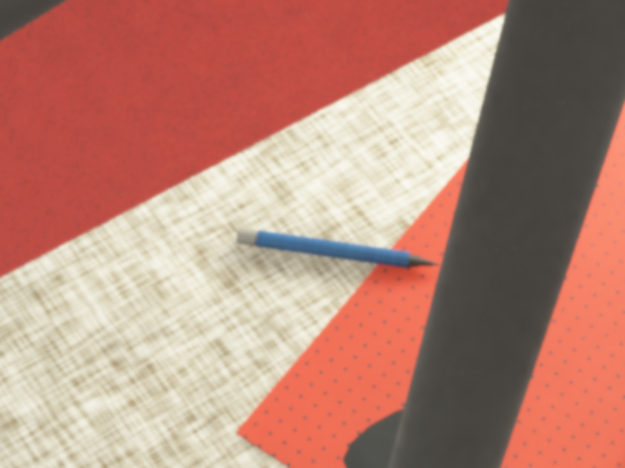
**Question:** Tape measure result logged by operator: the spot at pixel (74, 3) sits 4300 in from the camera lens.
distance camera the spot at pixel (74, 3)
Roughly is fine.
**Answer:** That 4300 in doesn't fit this picture. I'd estimate 111 in.

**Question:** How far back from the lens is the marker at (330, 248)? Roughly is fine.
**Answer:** 58 in from the camera.

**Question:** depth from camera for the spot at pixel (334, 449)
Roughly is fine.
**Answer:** The camera is 55 in from the spot at pixel (334, 449).

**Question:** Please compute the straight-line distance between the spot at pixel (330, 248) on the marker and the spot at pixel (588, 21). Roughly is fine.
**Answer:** Roughly 24 in in a straight line.

